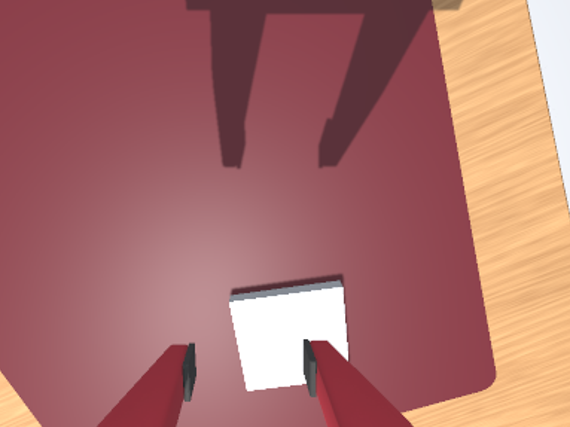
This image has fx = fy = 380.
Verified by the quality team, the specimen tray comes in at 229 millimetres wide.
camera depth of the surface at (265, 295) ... 252 millimetres
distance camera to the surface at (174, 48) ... 209 millimetres
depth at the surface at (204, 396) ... 281 millimetres
